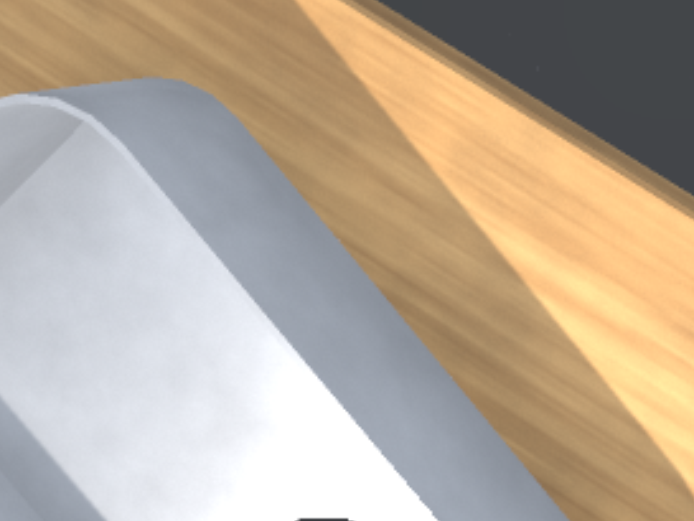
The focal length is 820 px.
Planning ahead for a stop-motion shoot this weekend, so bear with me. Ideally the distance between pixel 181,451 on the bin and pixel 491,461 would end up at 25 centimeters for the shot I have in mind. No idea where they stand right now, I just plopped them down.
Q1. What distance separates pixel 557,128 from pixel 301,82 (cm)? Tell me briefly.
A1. Around 9.3 centimeters, point to point.

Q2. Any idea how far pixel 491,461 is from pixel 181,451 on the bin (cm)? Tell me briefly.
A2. ~13.3 centimeters

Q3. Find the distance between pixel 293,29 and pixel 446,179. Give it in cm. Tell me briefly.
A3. It's about 7.5 centimeters.

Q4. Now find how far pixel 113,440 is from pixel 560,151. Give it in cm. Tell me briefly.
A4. About 22.2 centimeters.

